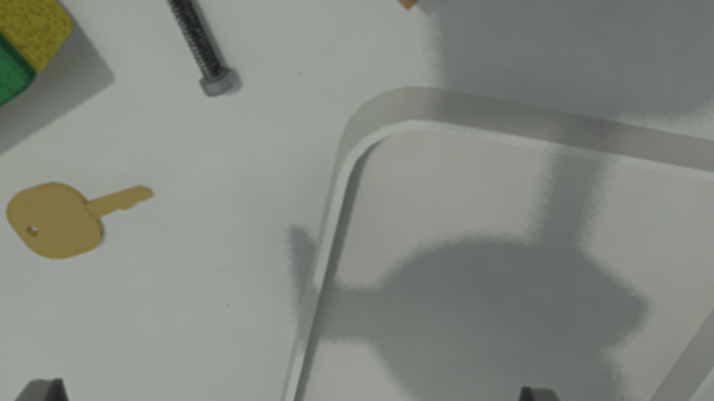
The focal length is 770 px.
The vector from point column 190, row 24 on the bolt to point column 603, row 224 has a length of 137 millimetres.
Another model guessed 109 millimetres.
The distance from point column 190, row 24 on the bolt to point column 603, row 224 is 137 millimetres.
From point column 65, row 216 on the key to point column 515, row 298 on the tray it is 150 millimetres.
